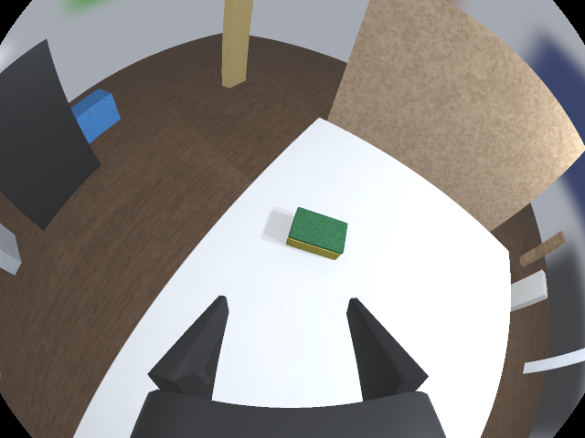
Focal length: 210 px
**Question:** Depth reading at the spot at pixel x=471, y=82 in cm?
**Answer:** 35 centimetres

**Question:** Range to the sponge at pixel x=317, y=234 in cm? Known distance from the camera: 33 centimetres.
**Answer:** 33 centimetres

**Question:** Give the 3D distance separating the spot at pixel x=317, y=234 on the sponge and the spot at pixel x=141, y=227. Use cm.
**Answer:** 131.5 centimetres

